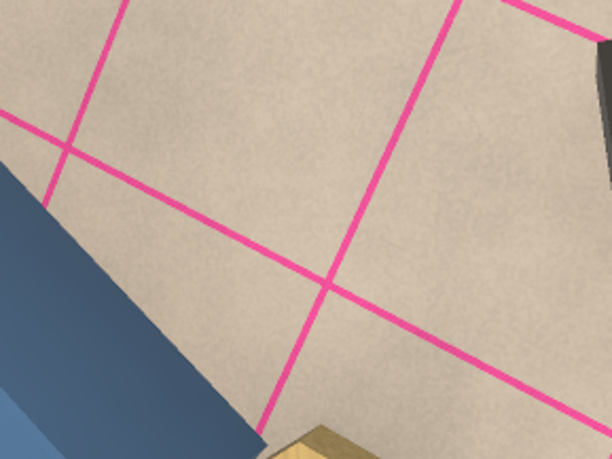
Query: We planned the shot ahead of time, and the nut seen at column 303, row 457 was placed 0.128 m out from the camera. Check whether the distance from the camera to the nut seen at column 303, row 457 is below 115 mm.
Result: No.
